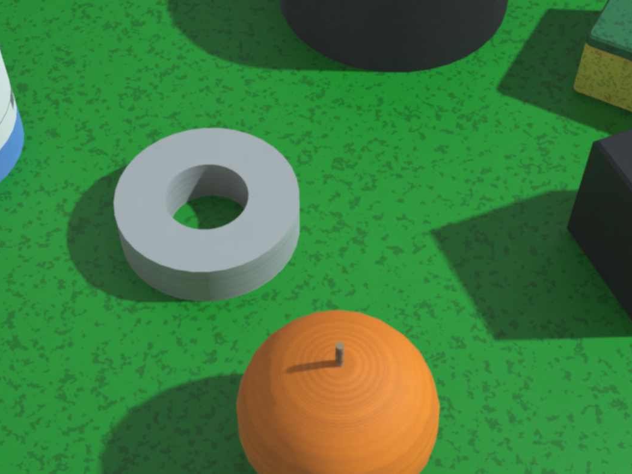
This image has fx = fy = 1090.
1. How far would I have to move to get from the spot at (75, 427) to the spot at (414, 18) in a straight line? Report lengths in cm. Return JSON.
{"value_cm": 21.6}
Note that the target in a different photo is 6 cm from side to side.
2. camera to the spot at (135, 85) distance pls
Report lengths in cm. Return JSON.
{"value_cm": 47.4}
